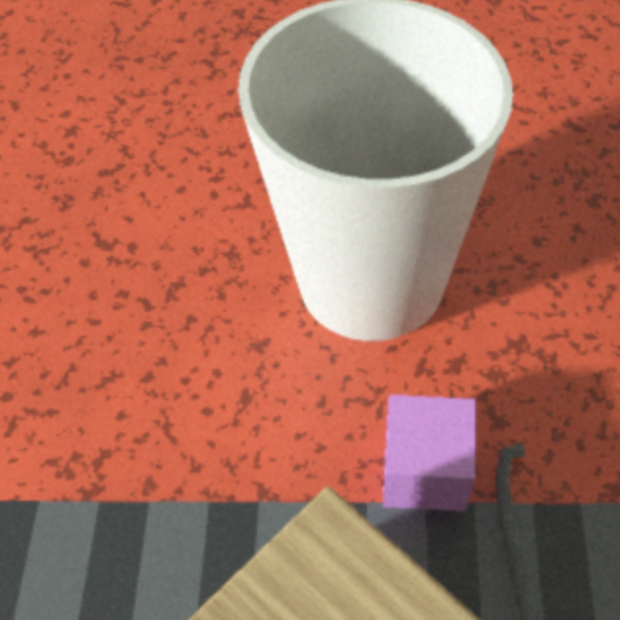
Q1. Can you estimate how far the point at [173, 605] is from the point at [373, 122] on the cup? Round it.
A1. Approx. 7 inches.

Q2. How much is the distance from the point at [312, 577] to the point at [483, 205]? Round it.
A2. Approx. 8 inches.

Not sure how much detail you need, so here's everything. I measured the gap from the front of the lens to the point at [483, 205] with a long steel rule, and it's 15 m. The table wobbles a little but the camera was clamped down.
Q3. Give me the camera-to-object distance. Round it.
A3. It looks closer to 15 inches, so I'd double-check that 15 m.

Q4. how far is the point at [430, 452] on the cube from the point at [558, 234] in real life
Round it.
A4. Approx. 5 inches.

